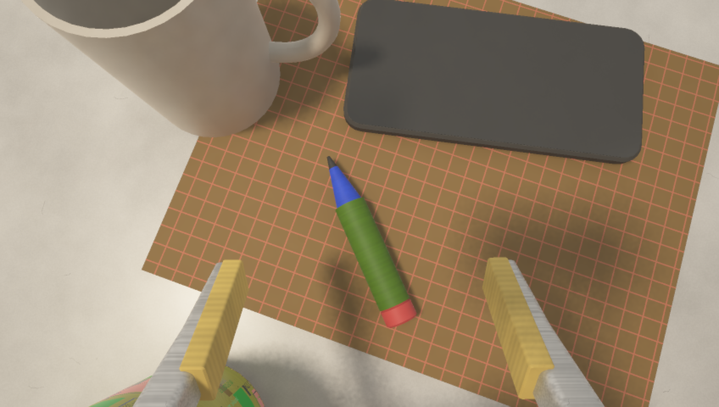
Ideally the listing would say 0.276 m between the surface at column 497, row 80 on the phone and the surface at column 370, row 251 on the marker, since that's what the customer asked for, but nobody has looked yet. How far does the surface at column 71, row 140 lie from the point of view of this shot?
About 0.237 m.
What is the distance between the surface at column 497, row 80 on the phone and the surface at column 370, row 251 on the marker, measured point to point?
About 0.116 m.
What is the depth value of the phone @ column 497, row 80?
About 0.23 m.
